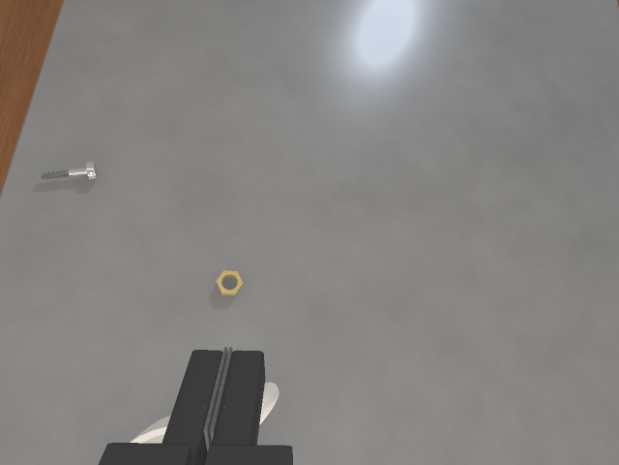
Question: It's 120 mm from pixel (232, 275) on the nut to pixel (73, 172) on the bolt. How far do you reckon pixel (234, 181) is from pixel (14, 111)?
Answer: 1017 mm

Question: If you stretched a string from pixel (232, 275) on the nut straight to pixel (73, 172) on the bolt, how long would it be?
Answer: 120 mm

